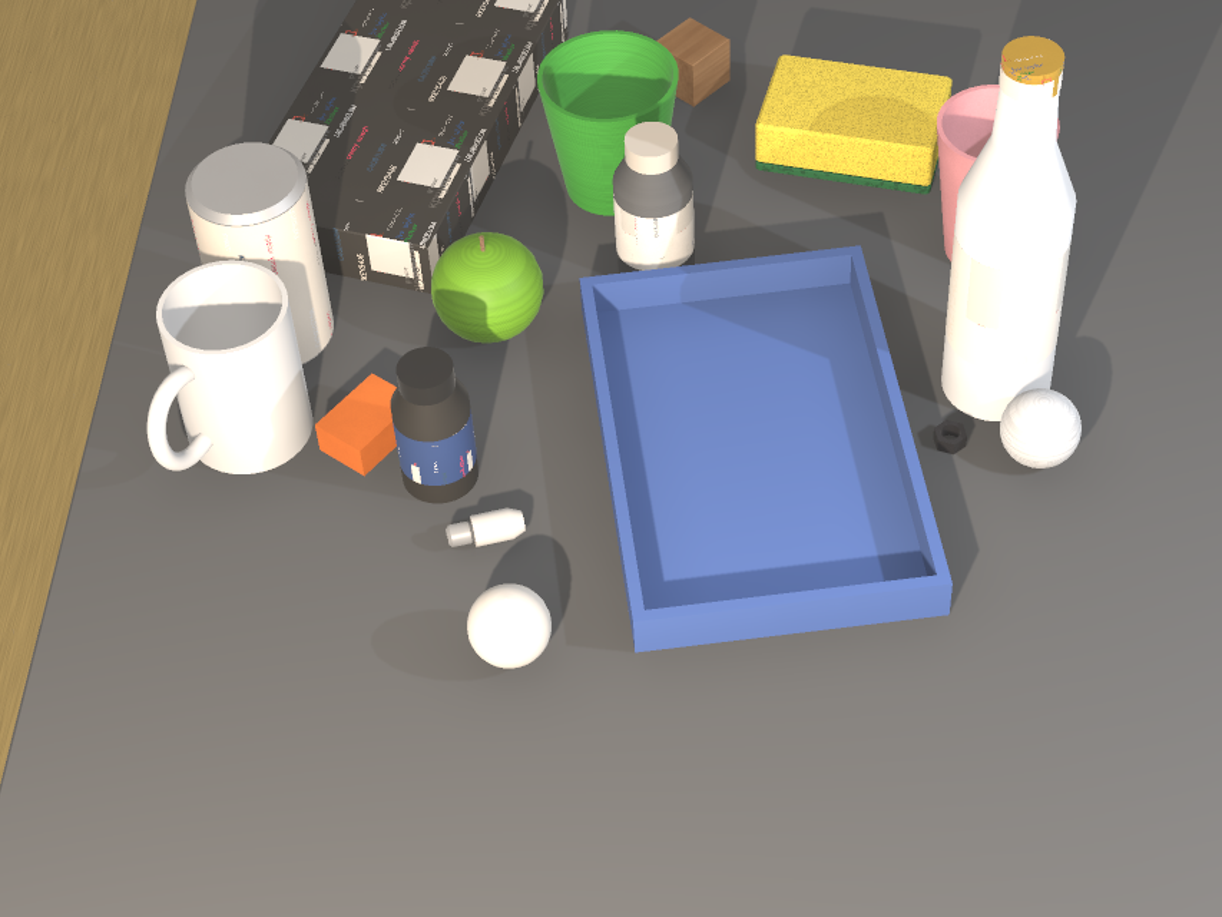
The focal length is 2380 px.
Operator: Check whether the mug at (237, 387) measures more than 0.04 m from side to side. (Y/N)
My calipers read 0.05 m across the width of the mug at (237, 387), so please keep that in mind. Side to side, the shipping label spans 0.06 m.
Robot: Y
